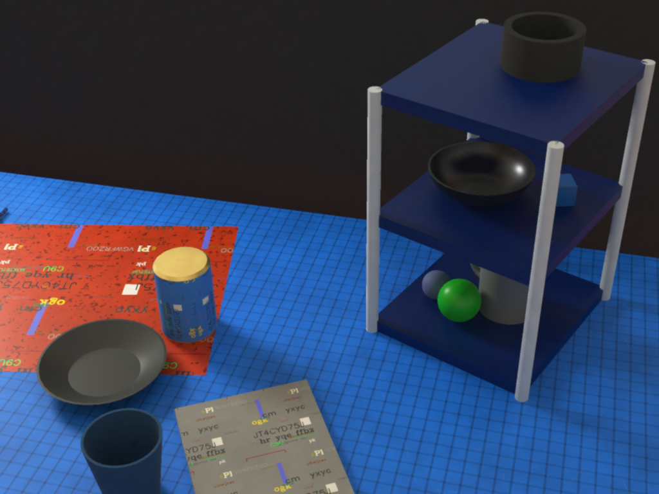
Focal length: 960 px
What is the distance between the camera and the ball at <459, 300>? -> approximately 1234 mm
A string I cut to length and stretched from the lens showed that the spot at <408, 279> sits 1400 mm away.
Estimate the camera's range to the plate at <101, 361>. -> approximately 1257 mm
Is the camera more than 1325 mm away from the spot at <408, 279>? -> yes
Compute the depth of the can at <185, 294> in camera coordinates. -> approximately 1239 mm
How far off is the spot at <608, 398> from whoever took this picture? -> approximately 1193 mm
